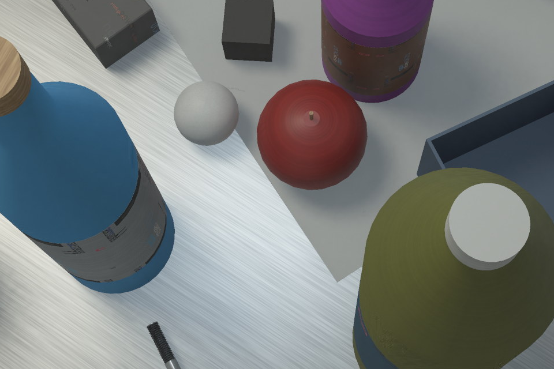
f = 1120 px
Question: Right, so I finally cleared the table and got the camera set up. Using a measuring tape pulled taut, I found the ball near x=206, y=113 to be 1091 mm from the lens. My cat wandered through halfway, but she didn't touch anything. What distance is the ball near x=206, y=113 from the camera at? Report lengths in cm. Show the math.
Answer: Depth = 109.1 cm (as stated)
No estimate is needed, so the answer is 109.1 cm.
